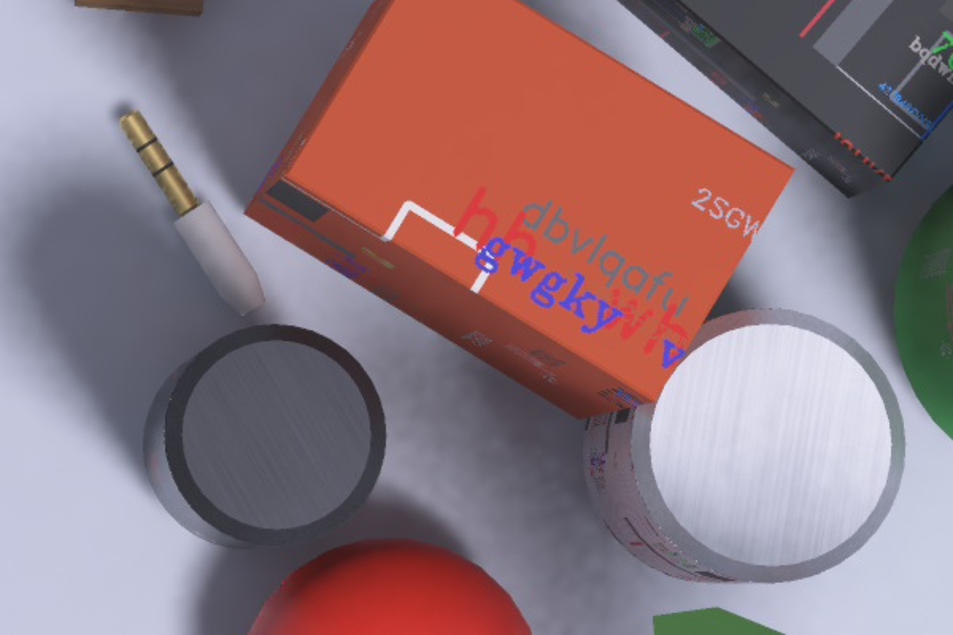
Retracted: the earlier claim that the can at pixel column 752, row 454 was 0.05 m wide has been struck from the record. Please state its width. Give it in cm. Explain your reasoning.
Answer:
Depth ≈ 170.6 cm
Edges: (676, 367), (839, 562)
Apparent size = √((839 - 676)² + (562 - 367)²) = 254 px
Focal length ≈ 7110 px
Physical size = depth × apparent size / focal length = 170.6 × 254 / 7110 = 6.1 cm
